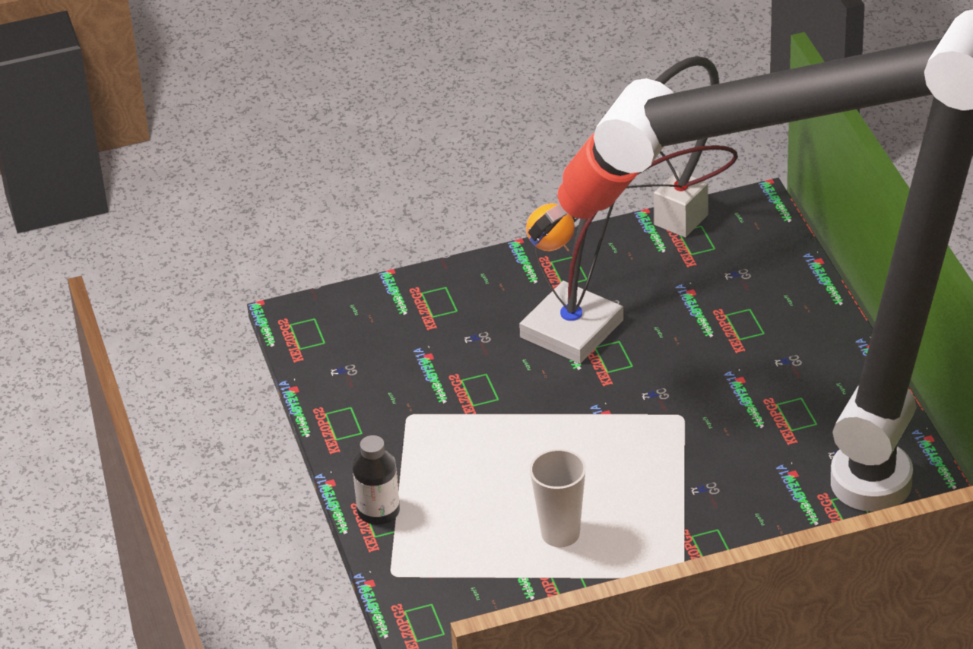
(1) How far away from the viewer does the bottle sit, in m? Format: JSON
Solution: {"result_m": 3.75}
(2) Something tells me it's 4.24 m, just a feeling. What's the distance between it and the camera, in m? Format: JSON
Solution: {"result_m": 3.75}
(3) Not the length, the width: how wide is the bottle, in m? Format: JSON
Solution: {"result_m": 0.05}
